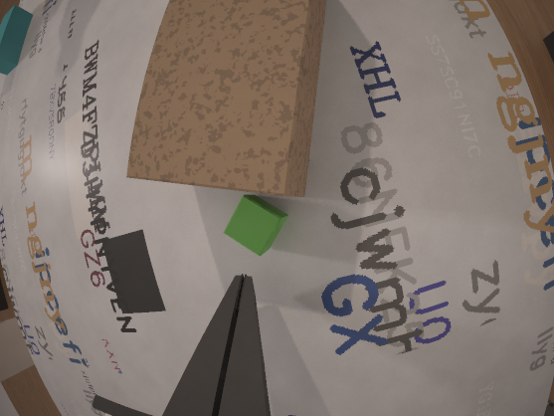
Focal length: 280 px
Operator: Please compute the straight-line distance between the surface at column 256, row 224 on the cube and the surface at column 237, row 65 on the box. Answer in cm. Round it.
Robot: Roughly 7 centimeters in a straight line.
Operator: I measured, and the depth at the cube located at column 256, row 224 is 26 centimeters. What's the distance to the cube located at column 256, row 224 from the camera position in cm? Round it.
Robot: Depth: 26 centimeters.
